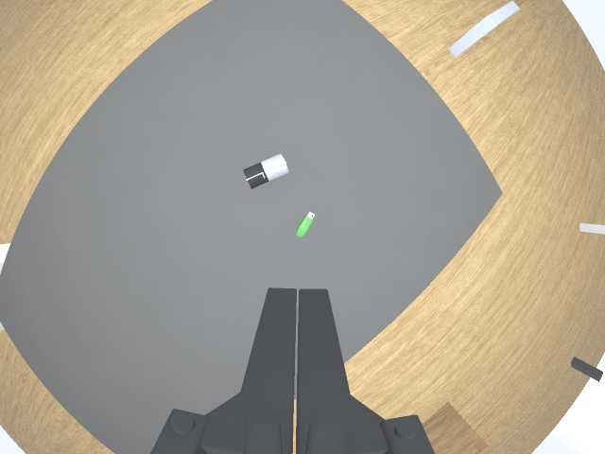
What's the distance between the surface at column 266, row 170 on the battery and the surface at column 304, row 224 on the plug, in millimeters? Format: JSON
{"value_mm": 82}

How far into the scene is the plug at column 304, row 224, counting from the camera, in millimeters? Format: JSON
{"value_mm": 322}

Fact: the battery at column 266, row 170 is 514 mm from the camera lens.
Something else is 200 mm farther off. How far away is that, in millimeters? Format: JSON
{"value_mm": 714}

